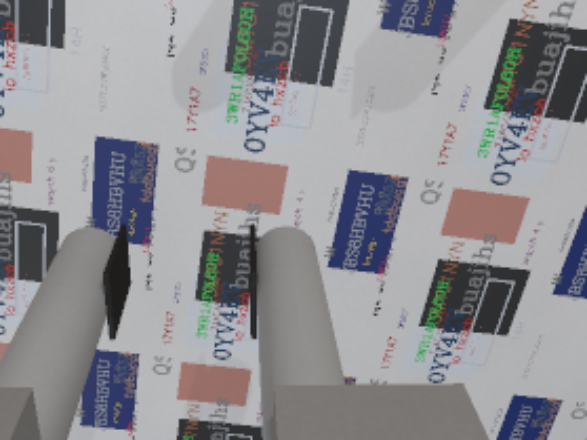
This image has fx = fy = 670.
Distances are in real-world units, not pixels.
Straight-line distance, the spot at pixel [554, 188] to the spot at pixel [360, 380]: 6 centimeters.
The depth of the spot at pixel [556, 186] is 15 centimeters.
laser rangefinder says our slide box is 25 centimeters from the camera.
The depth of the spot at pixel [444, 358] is 17 centimeters.
